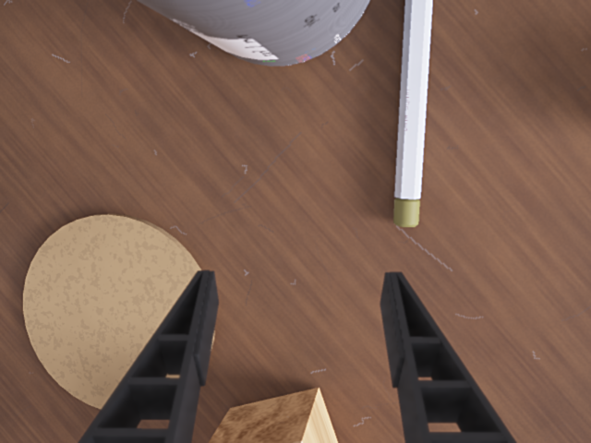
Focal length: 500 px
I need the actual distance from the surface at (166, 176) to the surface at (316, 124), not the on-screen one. 66 millimetres
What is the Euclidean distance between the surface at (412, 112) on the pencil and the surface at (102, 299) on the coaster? 151 millimetres
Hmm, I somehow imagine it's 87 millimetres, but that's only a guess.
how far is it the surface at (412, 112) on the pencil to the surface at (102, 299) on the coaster 151 millimetres
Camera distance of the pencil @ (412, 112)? 178 millimetres
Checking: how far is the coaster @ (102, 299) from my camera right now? 218 millimetres
